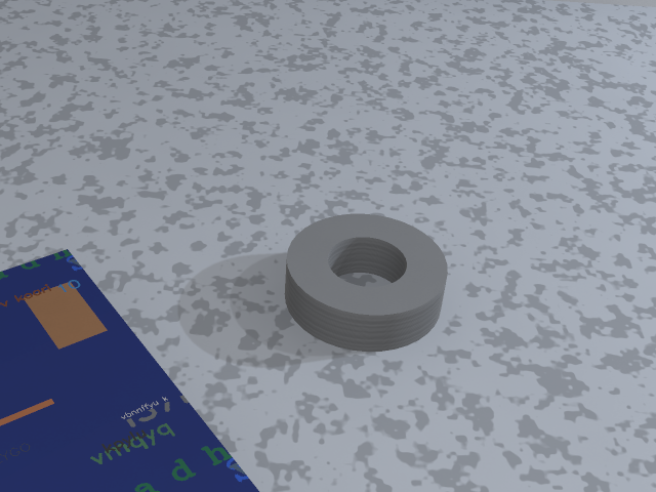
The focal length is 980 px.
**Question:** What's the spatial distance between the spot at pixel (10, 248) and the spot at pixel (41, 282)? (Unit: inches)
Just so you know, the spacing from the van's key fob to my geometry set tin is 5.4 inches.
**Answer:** My estimate is 2 inches.

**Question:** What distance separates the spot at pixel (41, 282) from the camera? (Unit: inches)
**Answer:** The camera is 14.8 inches from the spot at pixel (41, 282).

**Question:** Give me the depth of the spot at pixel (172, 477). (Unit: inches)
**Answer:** The camera is 12.1 inches from the spot at pixel (172, 477).

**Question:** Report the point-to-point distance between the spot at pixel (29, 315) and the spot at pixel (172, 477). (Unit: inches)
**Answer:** ~3.7 inches

